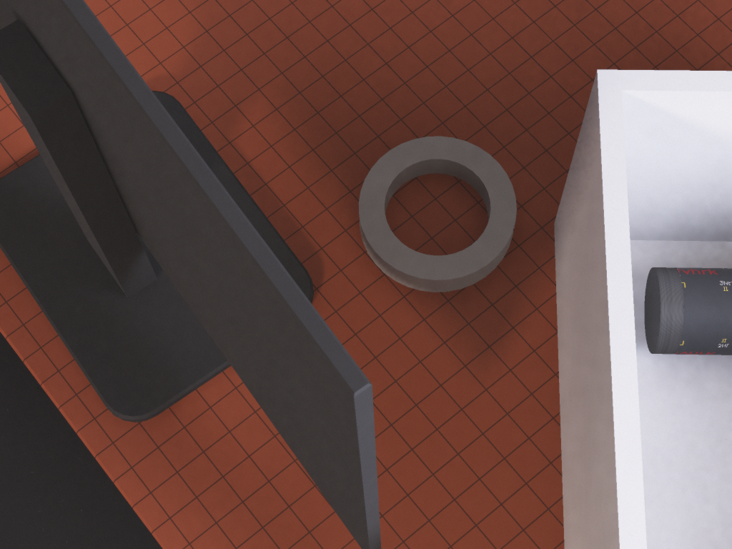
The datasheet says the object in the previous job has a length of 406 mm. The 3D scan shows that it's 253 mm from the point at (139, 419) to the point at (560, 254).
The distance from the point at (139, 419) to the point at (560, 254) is 253 mm.
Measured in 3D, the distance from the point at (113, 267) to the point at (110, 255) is 15 mm.
